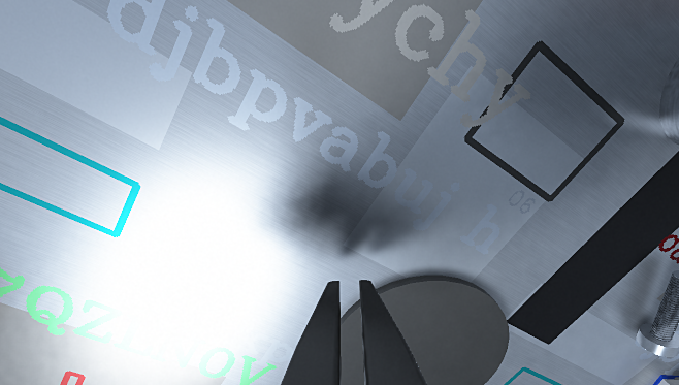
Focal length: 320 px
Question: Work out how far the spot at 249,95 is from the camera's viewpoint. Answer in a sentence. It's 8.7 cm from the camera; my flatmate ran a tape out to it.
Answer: The distance between the lens and the spot at 249,95 is 8.7 cm.

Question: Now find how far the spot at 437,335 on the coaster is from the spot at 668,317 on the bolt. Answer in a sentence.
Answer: Measured point to point, the spot at 668,317 on the bolt and the spot at 437,335 on the coaster are 8.9 cm apart.

